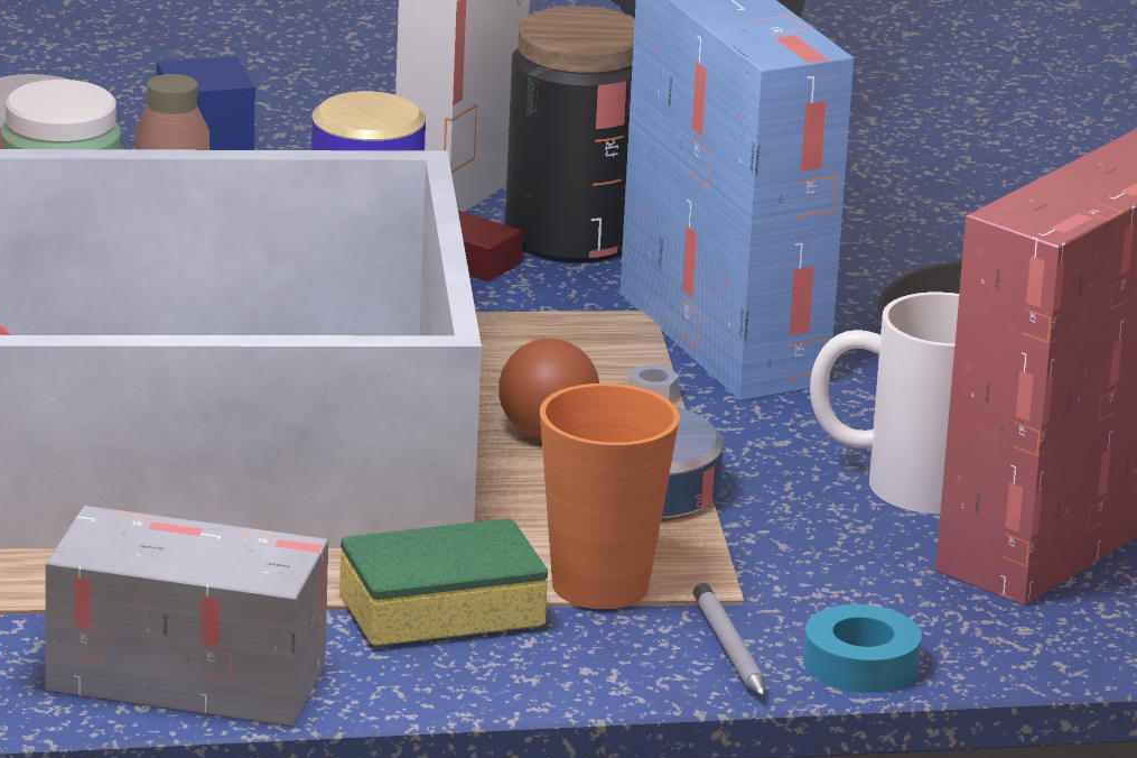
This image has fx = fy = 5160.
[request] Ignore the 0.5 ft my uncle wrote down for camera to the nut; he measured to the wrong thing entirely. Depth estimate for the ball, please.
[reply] 9.4 ft
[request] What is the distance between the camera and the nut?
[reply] 9.7 ft
